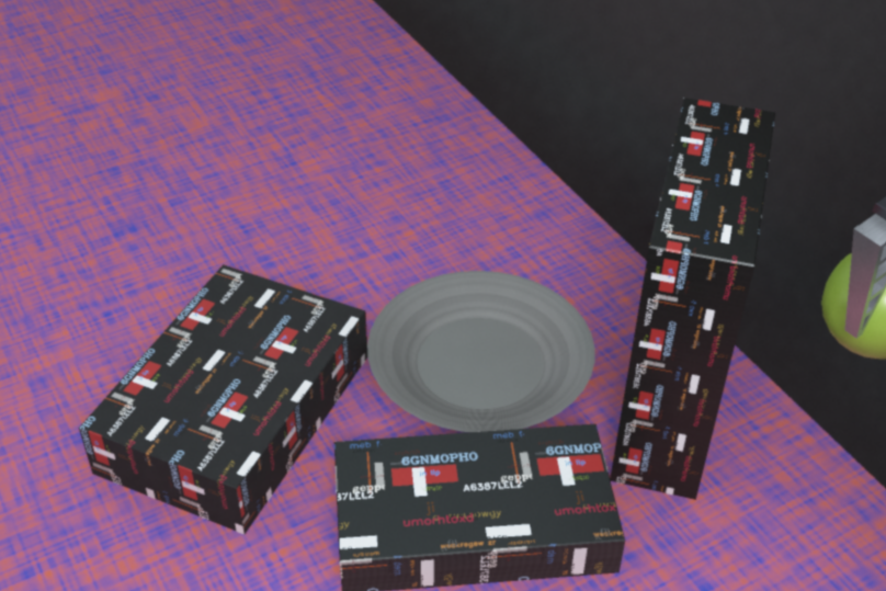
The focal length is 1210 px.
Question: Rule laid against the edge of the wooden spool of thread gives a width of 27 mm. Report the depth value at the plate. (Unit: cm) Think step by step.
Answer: True size ≈ 16.6 cm
Endpoints: (367, 351), (593, 351)
Apparent size = 593 − 367 = 226 px
Depth = focal length × true size ÷ apparent size = 1210 × 16.6 ÷ 226 = 88.9 cm
